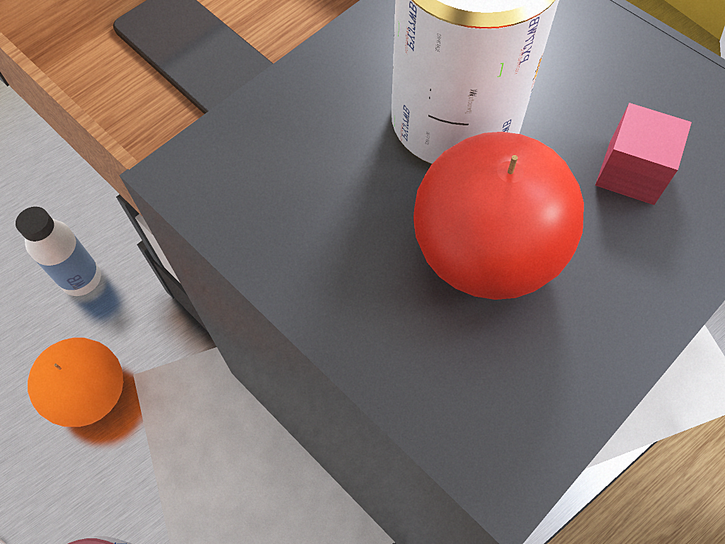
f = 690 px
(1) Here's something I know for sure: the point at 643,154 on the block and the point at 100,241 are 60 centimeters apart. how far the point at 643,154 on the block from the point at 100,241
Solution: 60 centimeters
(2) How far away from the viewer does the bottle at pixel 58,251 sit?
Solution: ~66.2 centimeters
